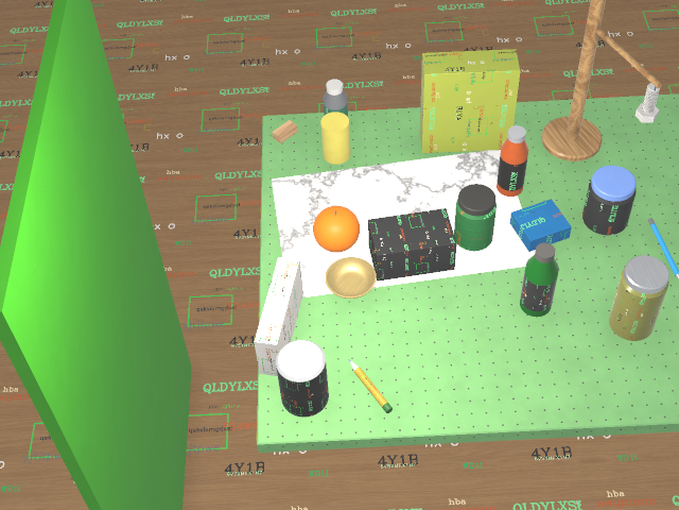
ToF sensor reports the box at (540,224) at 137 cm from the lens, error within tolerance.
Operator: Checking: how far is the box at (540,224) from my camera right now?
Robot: 137 cm
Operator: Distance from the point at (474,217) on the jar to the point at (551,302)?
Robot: 14 cm
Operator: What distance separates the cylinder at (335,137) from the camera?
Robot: 144 cm
